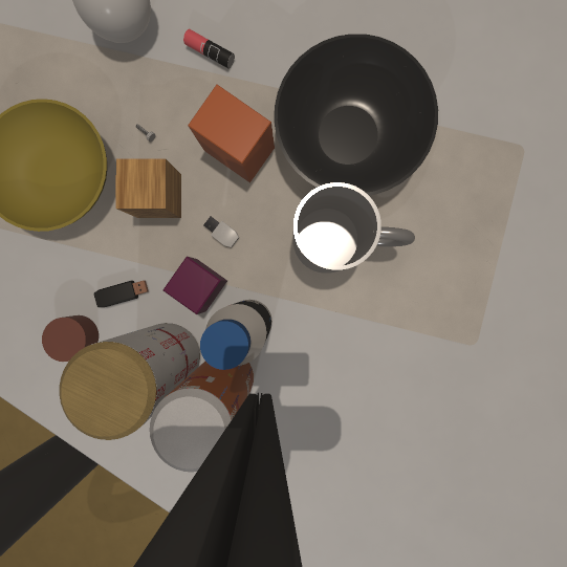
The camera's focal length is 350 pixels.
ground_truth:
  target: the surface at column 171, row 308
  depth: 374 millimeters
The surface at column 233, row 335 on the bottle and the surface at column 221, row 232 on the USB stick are 165 millimeters apart.
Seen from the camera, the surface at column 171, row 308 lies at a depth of 374 millimeters.
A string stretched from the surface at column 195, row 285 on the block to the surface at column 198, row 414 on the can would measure 135 millimeters.
